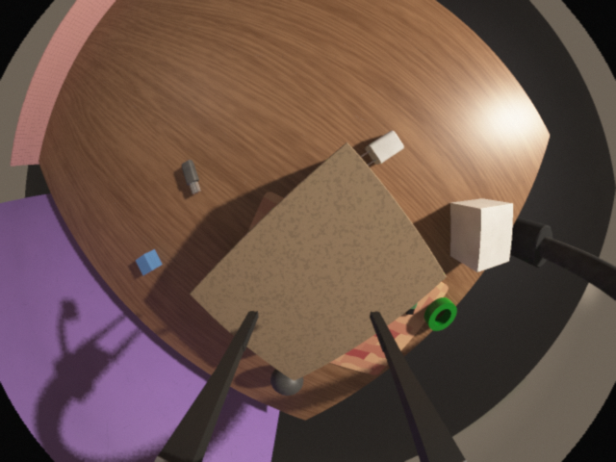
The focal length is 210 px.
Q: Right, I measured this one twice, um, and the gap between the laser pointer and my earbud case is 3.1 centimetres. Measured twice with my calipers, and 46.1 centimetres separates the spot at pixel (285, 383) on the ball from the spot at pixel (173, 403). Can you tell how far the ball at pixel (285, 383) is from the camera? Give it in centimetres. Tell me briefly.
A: Depth: 36.6 centimetres.
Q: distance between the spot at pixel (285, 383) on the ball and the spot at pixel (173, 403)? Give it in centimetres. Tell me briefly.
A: The answer is 46.1 centimetres.
